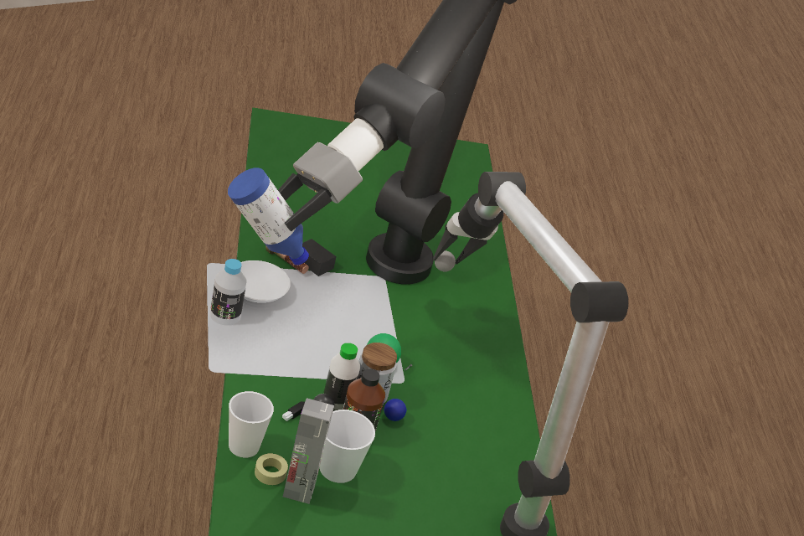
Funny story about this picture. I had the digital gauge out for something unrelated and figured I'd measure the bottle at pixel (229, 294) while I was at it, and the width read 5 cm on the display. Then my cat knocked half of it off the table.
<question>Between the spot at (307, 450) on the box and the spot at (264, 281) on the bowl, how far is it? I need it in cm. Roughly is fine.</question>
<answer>About 52 cm</answer>
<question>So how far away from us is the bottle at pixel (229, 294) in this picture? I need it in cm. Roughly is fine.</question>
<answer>About 211 cm</answer>
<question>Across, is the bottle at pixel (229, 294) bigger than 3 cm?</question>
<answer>Yes</answer>
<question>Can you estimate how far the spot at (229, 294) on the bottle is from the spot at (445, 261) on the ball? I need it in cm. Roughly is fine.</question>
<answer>About 38 cm</answer>
